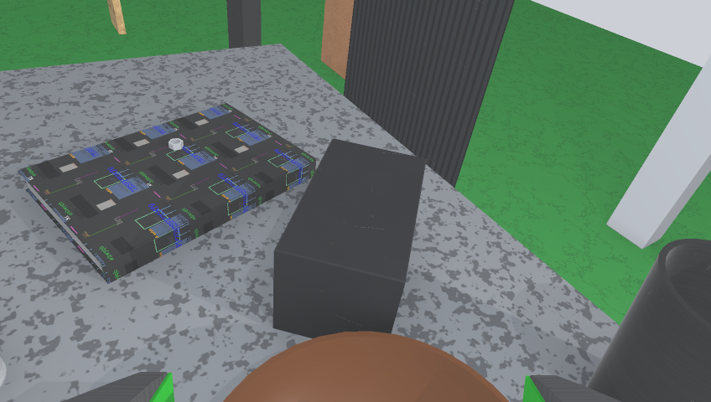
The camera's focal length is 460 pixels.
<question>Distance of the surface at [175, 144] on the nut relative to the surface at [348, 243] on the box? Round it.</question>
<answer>About 20 centimeters.</answer>
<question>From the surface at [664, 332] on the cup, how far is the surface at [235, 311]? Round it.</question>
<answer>About 22 centimeters.</answer>
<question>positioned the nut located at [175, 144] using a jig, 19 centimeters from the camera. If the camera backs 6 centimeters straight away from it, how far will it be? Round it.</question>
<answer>25 centimeters.</answer>
